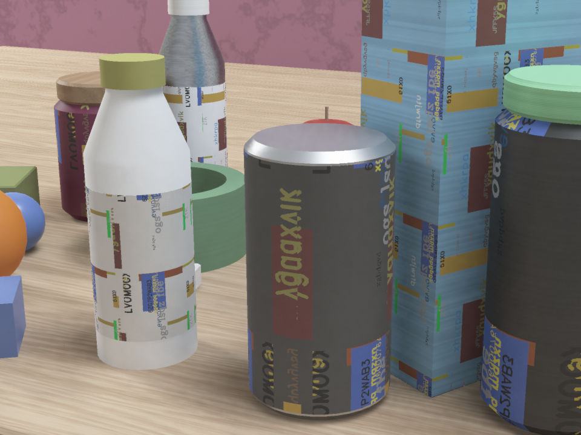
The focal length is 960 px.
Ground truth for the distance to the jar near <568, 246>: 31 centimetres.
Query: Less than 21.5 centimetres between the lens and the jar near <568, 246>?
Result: No
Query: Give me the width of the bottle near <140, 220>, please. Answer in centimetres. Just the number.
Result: 4
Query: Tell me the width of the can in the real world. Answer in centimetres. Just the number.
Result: 5.1
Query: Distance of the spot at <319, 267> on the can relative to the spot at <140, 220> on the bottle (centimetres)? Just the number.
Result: 8.1
